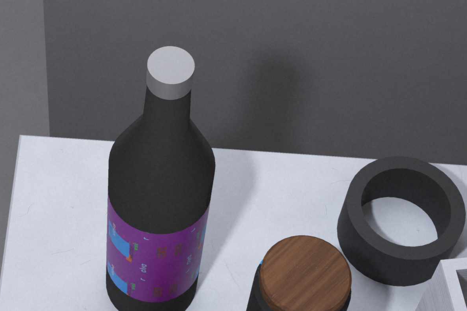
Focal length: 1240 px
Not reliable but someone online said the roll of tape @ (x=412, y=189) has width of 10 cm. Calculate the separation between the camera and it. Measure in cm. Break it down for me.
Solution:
Real size ≈ 9.8 cm
Edges: (346, 194), (453, 248)
Apparent size = √((453 − 346)² + (248 − 194)²) = 120 px
Depth = focal length × real size / apparent size = 1240 × 9.8 / 120 = 101.3 cm
